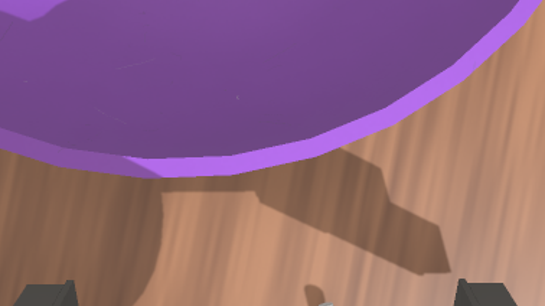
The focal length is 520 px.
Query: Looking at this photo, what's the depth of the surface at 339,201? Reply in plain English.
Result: Roughly 13 cm from the viewpoint.
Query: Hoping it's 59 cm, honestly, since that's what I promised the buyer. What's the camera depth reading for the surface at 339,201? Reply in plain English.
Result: The surface at 339,201 sits about 13 cm away.
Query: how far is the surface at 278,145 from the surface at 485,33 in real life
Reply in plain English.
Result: They're about 3.8 cm apart.
